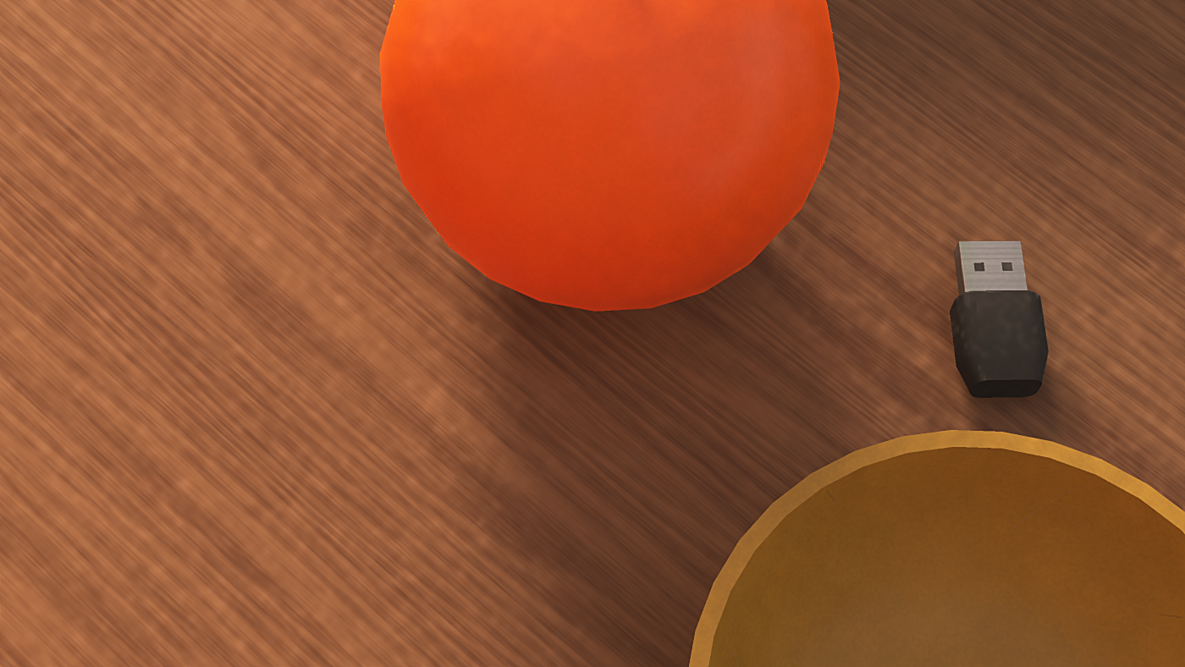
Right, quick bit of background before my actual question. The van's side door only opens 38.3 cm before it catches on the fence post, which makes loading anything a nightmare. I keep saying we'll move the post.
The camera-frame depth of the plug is 34 cm.
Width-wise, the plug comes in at 1.7 cm.
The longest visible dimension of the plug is 3.1 cm.
